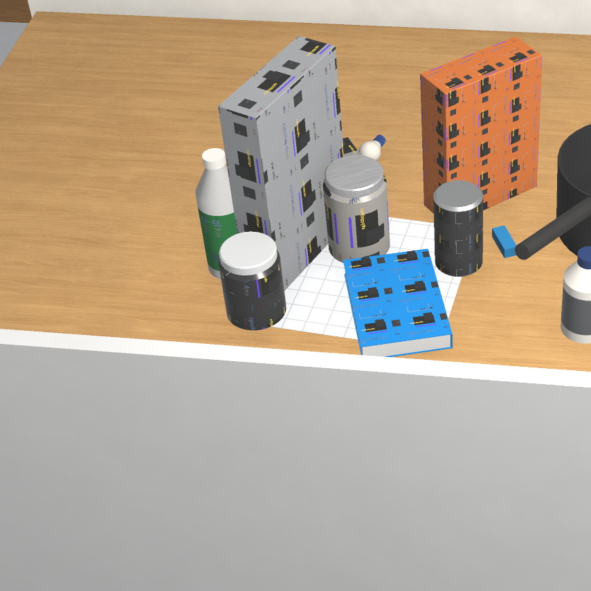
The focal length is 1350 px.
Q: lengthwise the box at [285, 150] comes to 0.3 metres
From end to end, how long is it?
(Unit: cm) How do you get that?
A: Actual size = 30.0 cm (given)
No estimate is needed, so the answer is 30.0 cm.
